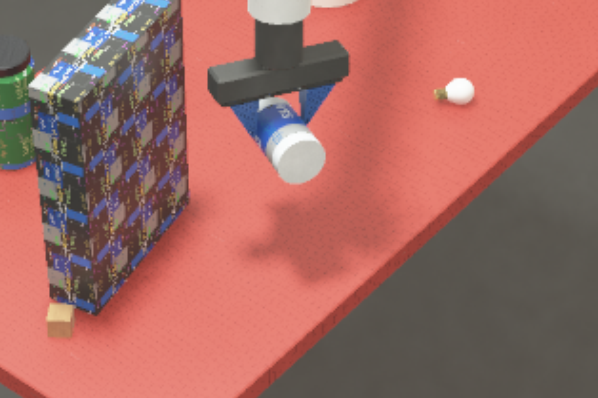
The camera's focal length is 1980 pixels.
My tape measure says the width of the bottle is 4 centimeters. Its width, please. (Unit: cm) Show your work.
Actual size ≈ 4.0 cm, as given
So the width is 4.0 cm.
